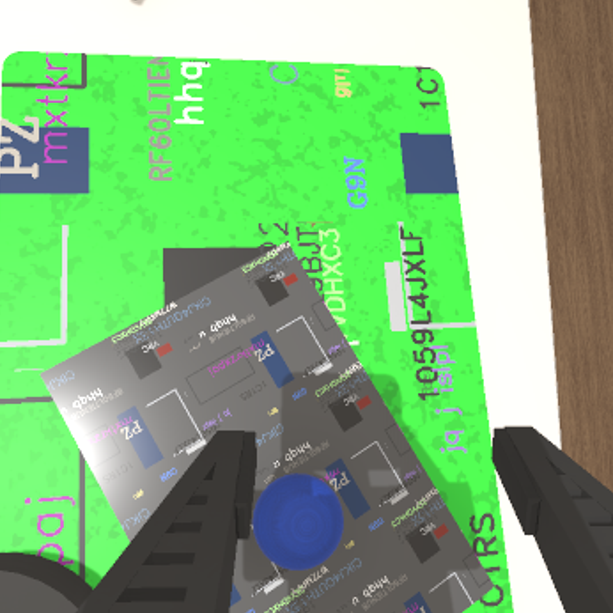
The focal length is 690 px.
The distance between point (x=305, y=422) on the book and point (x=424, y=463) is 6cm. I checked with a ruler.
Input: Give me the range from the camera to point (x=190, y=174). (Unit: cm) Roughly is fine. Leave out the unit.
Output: 32
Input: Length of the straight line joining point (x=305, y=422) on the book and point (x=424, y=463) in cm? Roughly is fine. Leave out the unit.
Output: 6
